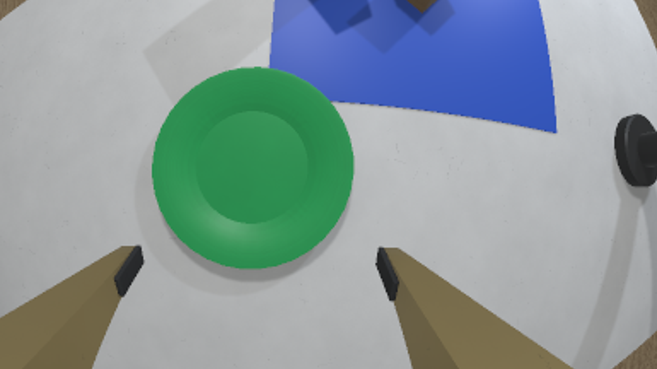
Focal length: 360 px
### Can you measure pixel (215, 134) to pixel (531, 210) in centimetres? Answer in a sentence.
They're about 31.5 centimeters apart.

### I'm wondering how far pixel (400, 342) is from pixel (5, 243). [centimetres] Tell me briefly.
Roughly 43.9 centimeters.

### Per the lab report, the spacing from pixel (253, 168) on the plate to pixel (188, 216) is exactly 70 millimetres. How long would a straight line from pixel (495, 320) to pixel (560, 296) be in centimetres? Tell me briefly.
33.9 centimeters

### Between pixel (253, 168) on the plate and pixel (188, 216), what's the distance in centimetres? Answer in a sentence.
I'll go with the given 7 centimeters.

